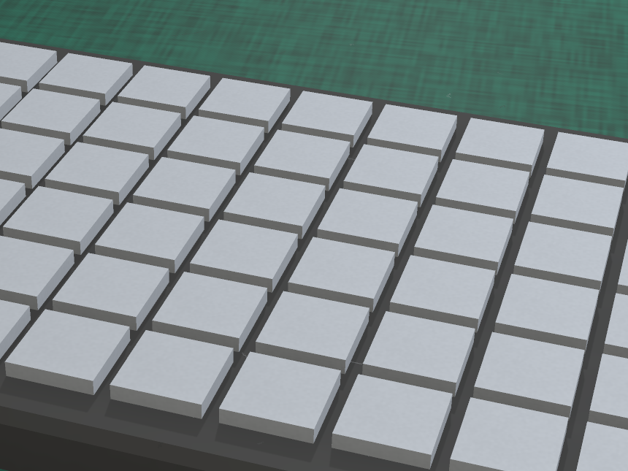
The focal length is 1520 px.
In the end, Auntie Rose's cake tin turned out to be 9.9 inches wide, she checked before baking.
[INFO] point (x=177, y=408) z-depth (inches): 9.8
